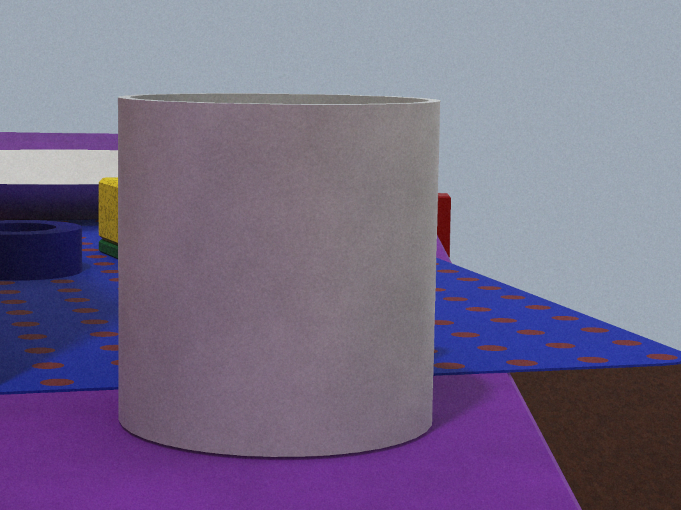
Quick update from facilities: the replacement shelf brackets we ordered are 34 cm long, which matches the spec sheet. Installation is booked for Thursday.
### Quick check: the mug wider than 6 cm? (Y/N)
Y

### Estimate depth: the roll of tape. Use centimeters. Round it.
The depth of the roll of tape is 64 cm.

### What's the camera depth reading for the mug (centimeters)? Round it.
The mug has a depth from the camera of 36 cm.

